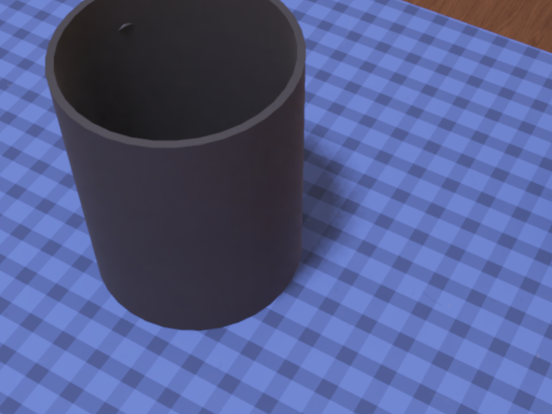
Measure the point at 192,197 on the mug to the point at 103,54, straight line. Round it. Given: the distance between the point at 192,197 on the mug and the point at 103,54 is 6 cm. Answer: 6 cm
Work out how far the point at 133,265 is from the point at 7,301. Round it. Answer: approximately 5 cm
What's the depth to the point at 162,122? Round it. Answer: approximately 30 cm
